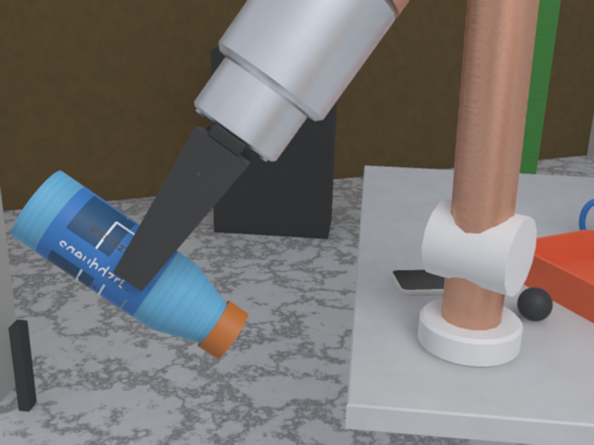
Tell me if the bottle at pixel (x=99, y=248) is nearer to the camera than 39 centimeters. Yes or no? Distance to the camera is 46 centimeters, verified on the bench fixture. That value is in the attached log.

No

